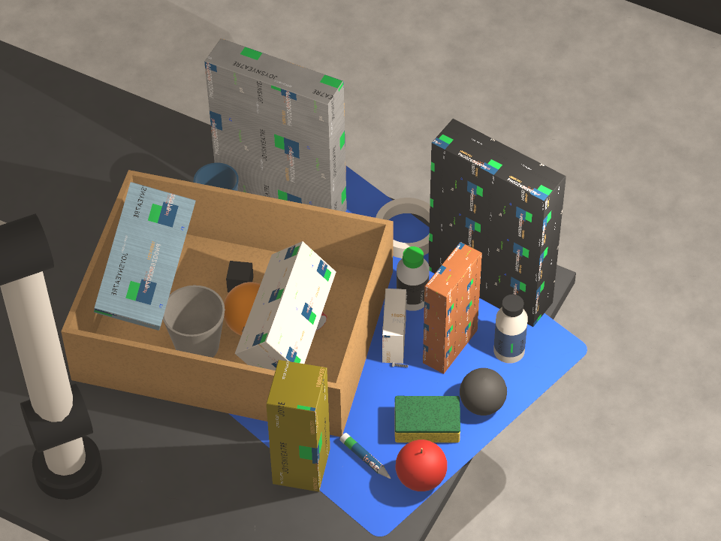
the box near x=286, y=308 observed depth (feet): 9.7
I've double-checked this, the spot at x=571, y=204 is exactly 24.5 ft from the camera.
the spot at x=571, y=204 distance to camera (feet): 24.5
